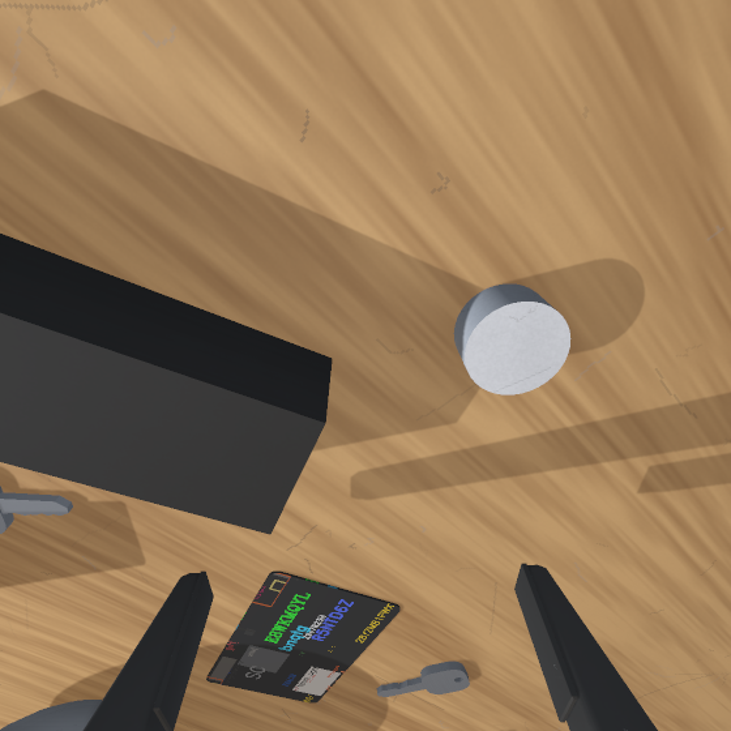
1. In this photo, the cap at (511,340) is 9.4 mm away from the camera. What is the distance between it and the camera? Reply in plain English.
9.4 mm can't be right. It looks like about 9.4 cm.
